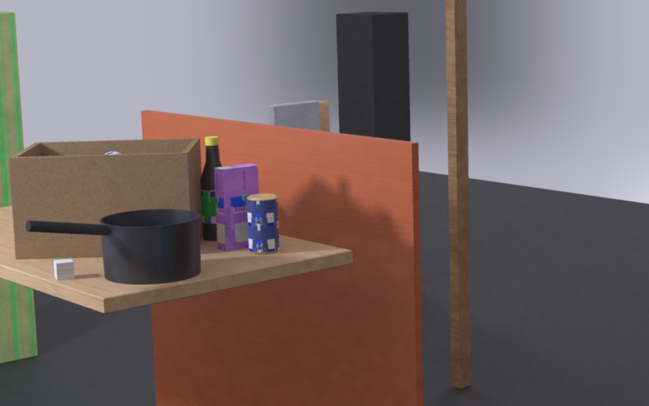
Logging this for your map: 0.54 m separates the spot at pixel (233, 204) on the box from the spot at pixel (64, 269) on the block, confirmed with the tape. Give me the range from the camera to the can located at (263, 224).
~3.88 m
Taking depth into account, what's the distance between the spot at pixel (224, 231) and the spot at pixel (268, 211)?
~0.16 m
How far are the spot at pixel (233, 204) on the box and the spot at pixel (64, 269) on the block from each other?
0.54 m
